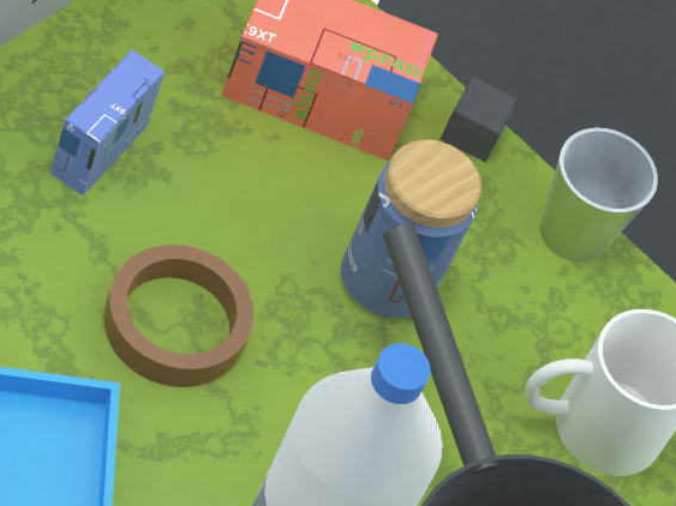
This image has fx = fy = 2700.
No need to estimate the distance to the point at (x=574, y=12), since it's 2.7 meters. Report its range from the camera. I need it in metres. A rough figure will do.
2.7 meters
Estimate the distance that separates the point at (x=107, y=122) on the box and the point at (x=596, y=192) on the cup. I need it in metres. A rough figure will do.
0.4 meters
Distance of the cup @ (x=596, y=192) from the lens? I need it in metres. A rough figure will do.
2.2 meters
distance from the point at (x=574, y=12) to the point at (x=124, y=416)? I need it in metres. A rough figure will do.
0.9 meters
